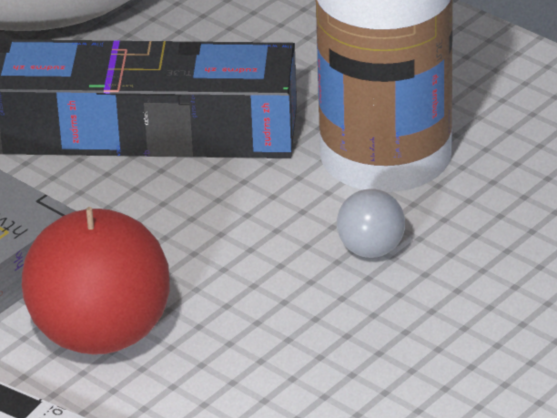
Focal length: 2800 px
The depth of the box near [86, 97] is 50.6 inches.
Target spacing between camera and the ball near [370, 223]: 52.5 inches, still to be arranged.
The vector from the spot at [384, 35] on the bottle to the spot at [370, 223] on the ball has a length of 3.2 inches.
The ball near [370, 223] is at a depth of 48 inches.
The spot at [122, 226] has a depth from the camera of 46.1 inches.
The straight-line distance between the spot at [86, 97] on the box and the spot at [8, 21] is 3.3 inches.
